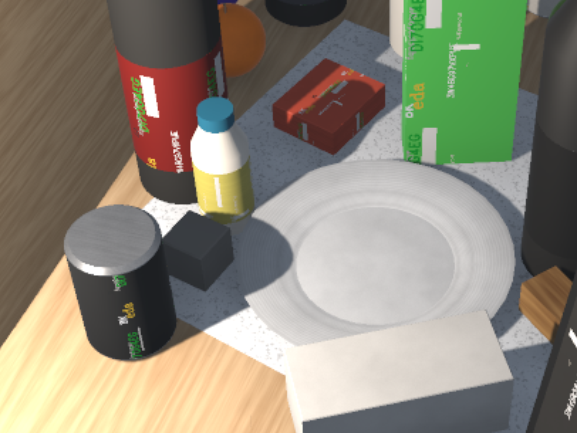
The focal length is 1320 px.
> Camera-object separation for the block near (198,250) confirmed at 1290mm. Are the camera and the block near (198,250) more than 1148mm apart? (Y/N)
Y
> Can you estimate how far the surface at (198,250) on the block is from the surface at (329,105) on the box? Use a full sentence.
The Euclidean distance from the surface at (329,105) on the box to the surface at (198,250) on the block measures 263mm.
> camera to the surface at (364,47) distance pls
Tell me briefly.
The camera depth at the surface at (364,47) is 1578mm.
